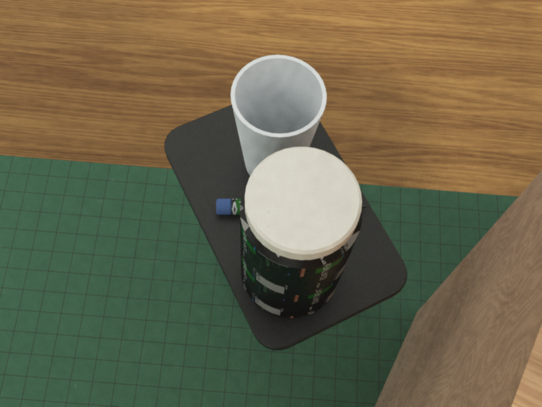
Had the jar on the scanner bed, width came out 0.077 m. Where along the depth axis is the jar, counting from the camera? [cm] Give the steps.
Physical size ≈ 7.7 cm (your figure)
Endpoints: (240, 232), (359, 232)
Size in the image = 359 − 240 = 119 px
Focal length ≈ 700 px
Depth = focal length × physical size / size in the image = 700 × 7.7 / 119 = 45.3 cm
